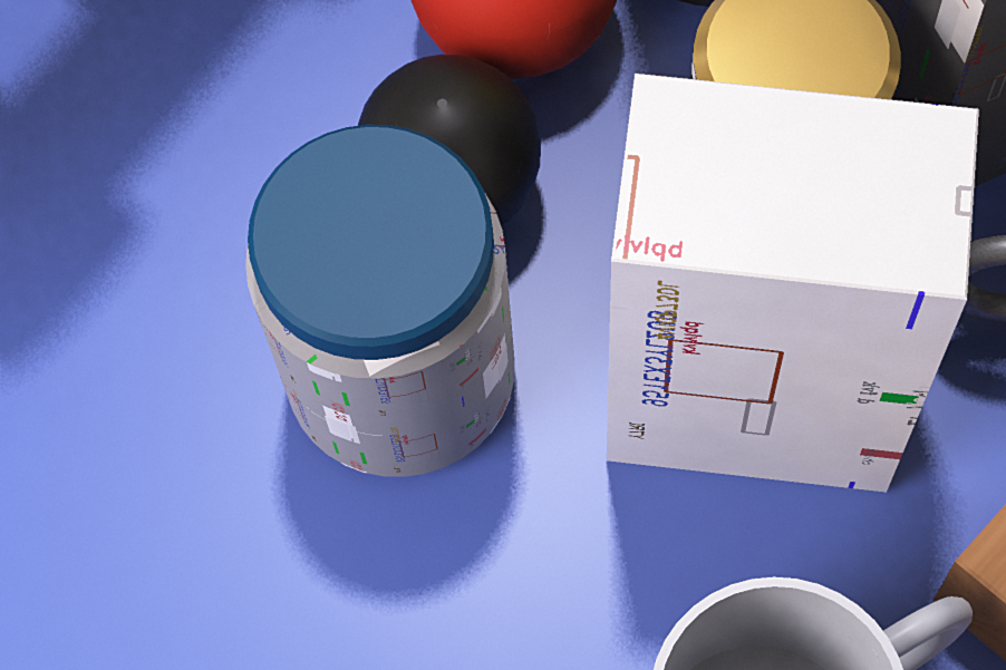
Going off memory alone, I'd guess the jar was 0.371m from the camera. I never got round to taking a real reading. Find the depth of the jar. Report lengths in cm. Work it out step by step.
Real size ≈ 7.9 cm
Opposite edges: (267, 339), (505, 260)
Apparent size = √((505 - 267)² + (339 - 260)²) = 251 px
Focal length ≈ 2130 px
Distance = focal length × real size / apparent size = 2130 × 7.9 / 251 = 67.0 cm
